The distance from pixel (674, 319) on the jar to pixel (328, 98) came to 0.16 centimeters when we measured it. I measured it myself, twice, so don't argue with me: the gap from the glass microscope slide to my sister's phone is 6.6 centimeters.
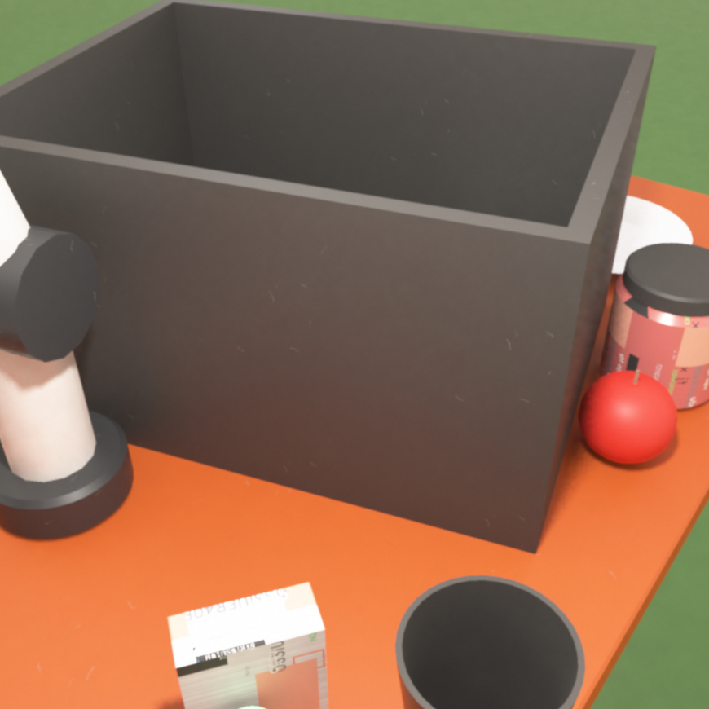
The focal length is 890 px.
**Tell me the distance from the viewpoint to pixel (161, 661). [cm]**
49.2 centimeters

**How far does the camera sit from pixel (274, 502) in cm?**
58.9 centimeters

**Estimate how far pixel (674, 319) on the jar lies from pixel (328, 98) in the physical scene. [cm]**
Roughly 33.4 centimeters. The 0.16 centimeters figure must have the wrong number or unit.

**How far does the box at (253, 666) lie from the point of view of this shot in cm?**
40.5 centimeters

